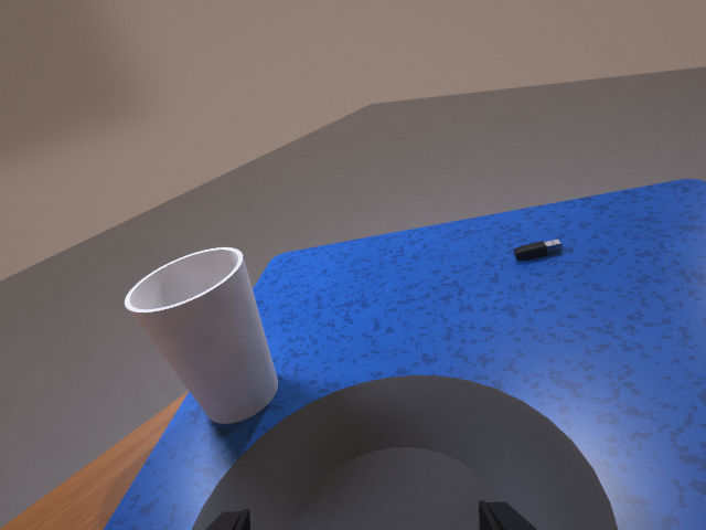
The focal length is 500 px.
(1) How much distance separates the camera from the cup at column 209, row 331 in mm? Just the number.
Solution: 298
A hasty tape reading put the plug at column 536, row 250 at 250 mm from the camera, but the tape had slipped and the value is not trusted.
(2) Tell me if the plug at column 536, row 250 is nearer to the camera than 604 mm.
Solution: Yes
